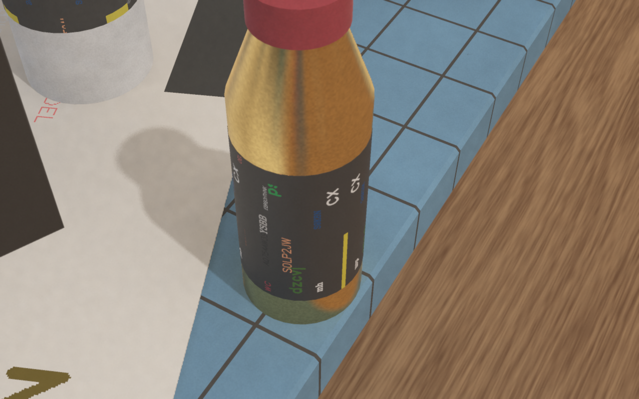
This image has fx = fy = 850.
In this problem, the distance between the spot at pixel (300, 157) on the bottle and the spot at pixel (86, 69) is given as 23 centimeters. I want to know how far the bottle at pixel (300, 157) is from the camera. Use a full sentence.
Relative to the camera, the bottle at pixel (300, 157) sits at a depth of 34 centimeters.
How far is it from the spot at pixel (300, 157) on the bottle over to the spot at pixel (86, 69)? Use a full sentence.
The segment joining the spot at pixel (300, 157) on the bottle and the spot at pixel (86, 69) has a length of 23 centimeters.
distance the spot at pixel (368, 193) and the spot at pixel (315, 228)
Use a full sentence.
The vector from the spot at pixel (368, 193) to the spot at pixel (315, 228) has a length of 12 centimeters.
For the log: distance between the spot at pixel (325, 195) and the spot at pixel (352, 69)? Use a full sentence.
A string stretched from the spot at pixel (325, 195) to the spot at pixel (352, 69) would measure 6 centimeters.
